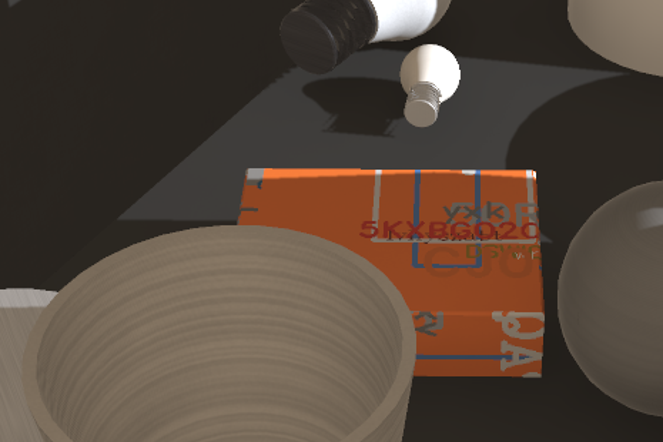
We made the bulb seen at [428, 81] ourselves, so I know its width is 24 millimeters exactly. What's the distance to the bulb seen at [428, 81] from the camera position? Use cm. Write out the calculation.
Actual size = 2.4 cm, as given
Endpoints: (402, 85), (456, 85)
Size in the image = 456 − 402 = 54 px
Focal length ≈ 1590 px
Depth = focal length × actual size / size in the image = 1590 × 2.4 / 54 = 70.7 cm
